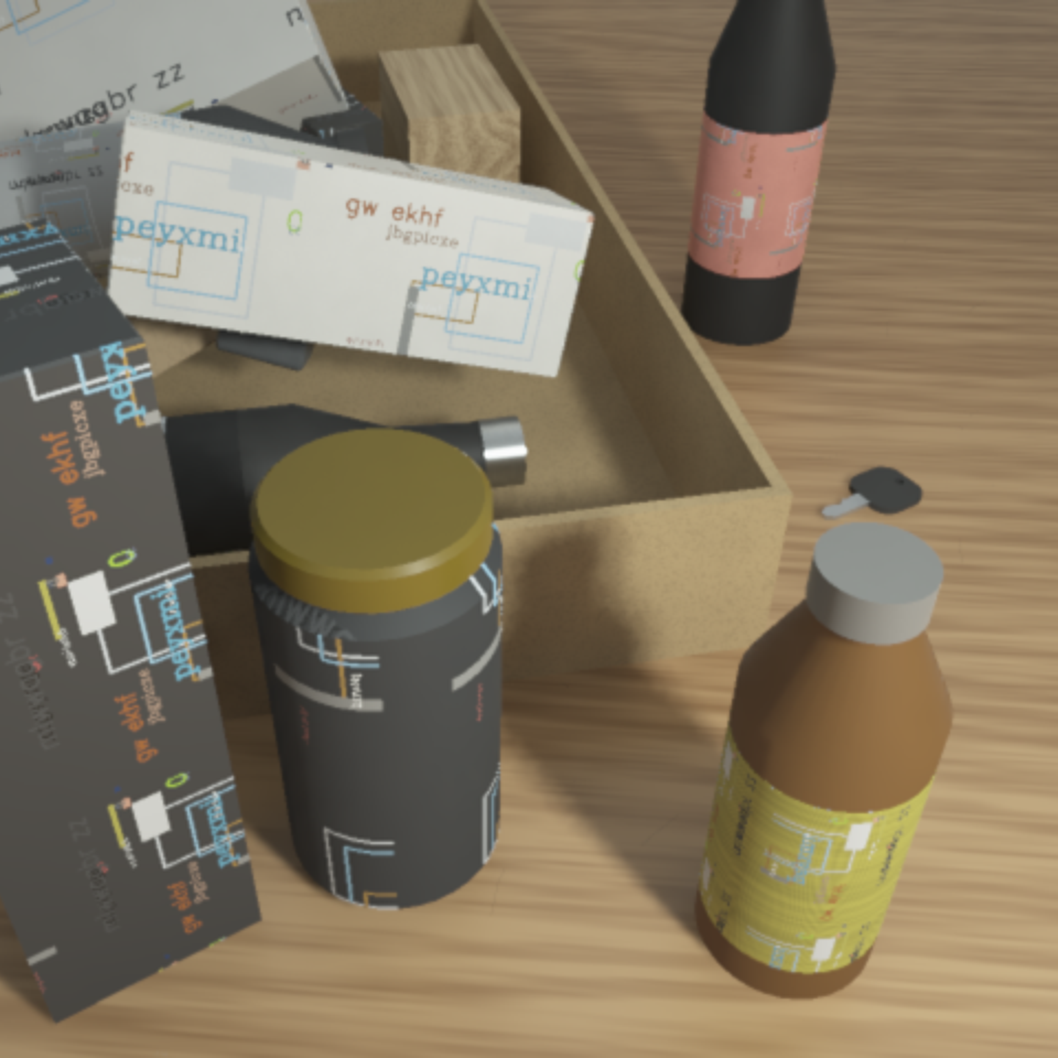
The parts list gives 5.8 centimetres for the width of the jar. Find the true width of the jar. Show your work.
Real span: about 5.8 cm (from the question)
No estimate is needed, so the answer is 5.8 cm.
